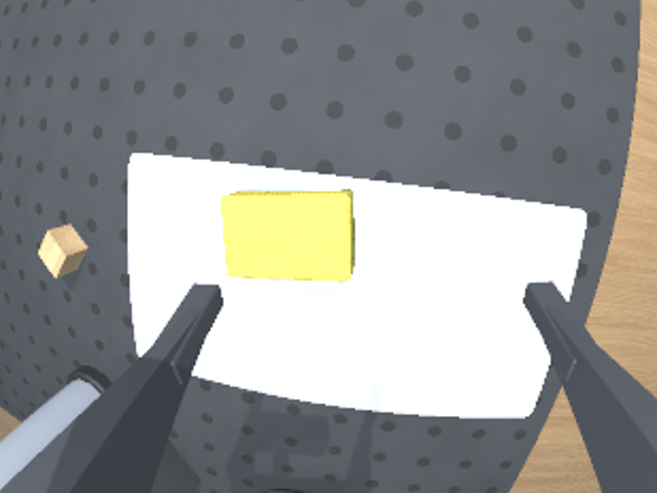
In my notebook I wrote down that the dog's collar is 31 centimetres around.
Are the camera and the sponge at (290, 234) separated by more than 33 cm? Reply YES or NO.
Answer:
NO
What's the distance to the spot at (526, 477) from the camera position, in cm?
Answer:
~142.1 cm
